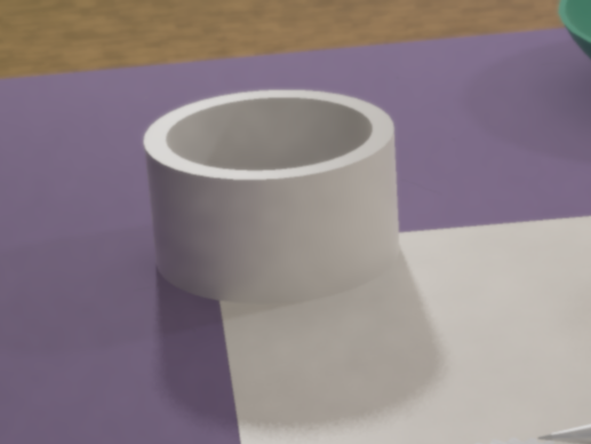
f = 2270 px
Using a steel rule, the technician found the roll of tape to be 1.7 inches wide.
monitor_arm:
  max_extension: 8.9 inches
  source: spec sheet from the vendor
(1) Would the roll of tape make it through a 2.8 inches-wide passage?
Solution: yes
